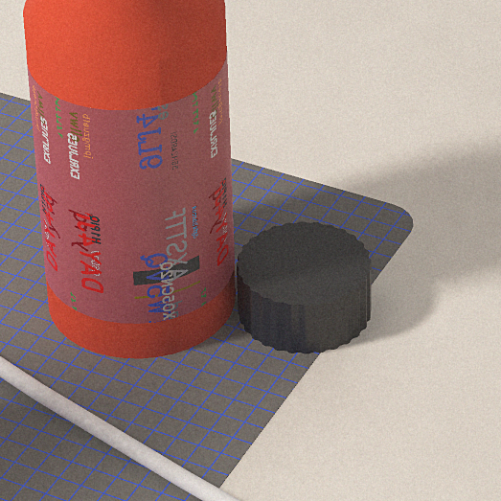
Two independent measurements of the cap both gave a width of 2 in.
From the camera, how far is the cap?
40.3 in
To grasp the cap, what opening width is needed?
2 in
